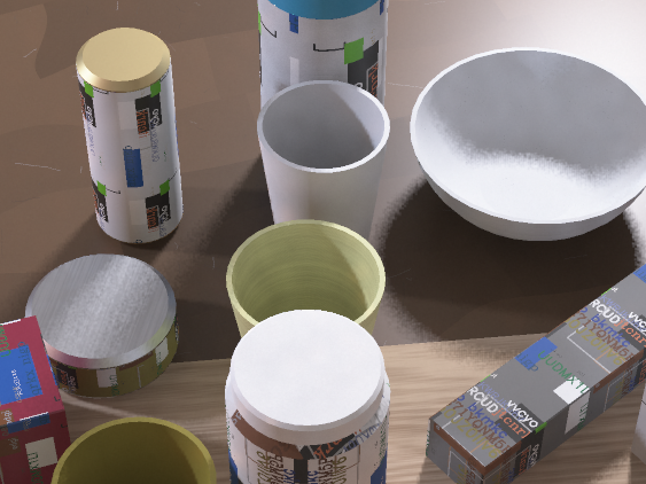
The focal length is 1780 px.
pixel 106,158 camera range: 1.036 meters.
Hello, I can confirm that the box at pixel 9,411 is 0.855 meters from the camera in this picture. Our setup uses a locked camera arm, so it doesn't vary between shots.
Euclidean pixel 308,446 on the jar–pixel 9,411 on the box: 0.159 meters.
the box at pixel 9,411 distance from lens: 0.855 meters.
